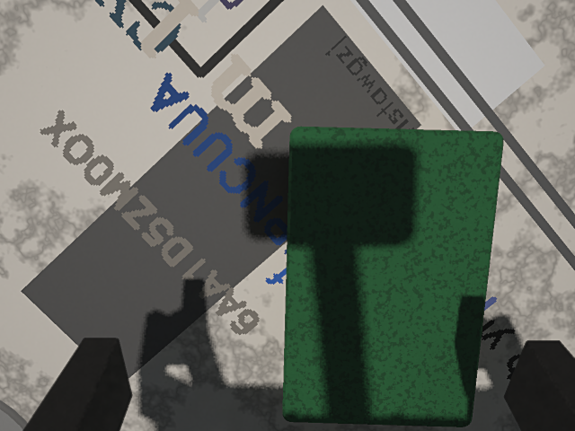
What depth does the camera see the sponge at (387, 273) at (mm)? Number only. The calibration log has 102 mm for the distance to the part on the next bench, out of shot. 149
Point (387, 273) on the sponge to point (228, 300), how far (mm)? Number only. 71
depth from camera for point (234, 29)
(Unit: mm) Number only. 164
